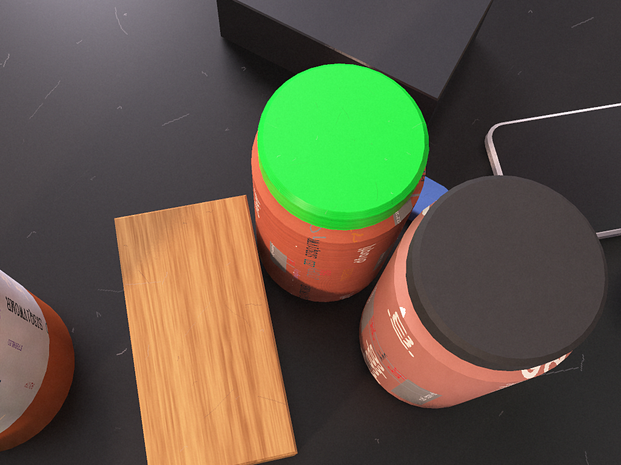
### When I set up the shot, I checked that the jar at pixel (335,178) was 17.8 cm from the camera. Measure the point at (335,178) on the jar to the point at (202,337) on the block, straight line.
I get 6.9 cm.

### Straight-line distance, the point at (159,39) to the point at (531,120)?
Straight line: 15.3 cm.

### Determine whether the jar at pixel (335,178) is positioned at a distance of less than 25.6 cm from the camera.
yes

